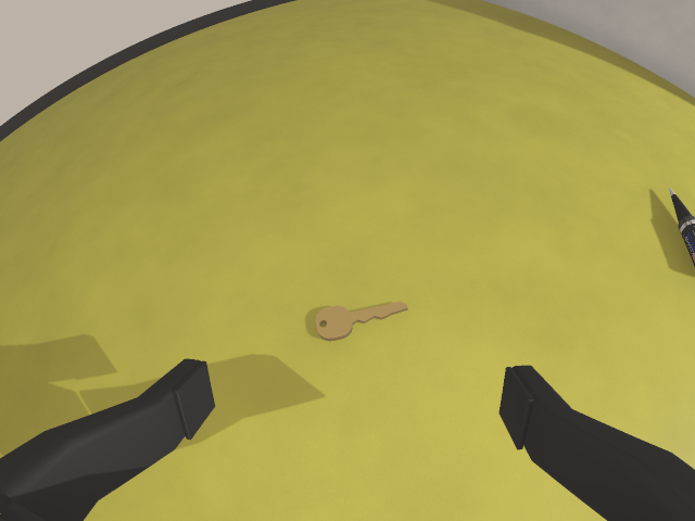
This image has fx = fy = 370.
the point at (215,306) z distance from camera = 20.2 centimetres
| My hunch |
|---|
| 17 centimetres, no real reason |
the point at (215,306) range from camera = 20.2 centimetres
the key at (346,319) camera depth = 18.5 centimetres
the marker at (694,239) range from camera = 17.6 centimetres
